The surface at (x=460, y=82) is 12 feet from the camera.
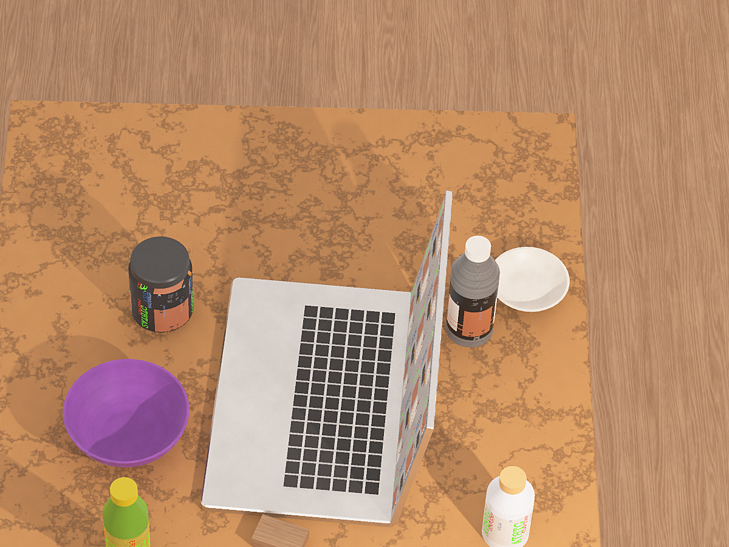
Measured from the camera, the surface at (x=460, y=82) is 12 feet away.
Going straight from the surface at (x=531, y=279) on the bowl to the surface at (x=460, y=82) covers 3.2 feet.
